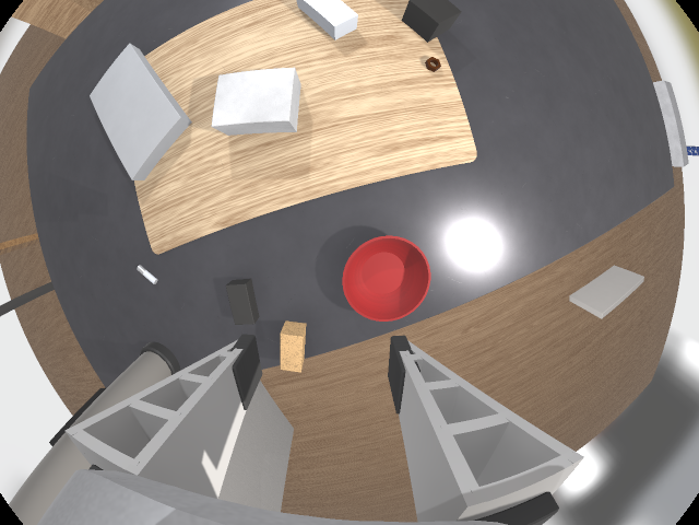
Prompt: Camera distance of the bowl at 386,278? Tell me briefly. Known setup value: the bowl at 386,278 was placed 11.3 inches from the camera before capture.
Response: 11.3 inches.

